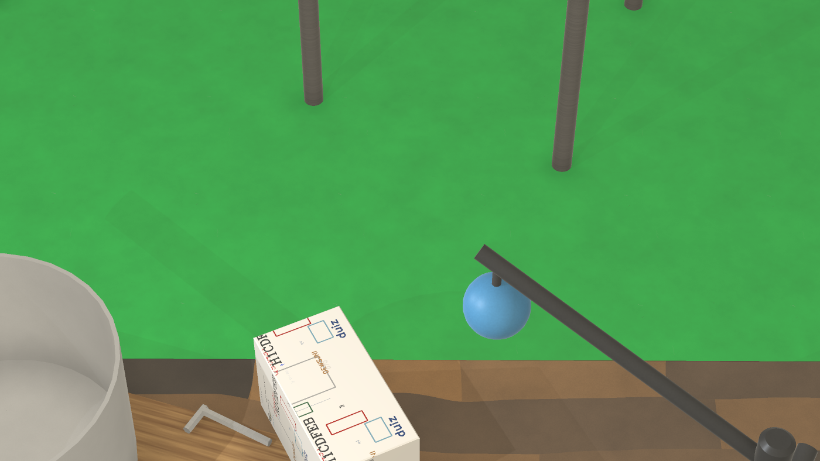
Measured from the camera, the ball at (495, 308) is 59.6 cm away.
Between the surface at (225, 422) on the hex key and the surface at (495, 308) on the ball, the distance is 55.8 cm.
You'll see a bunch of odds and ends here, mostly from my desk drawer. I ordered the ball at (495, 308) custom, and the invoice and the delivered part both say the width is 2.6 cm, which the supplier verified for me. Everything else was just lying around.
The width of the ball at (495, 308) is 2.6 cm.
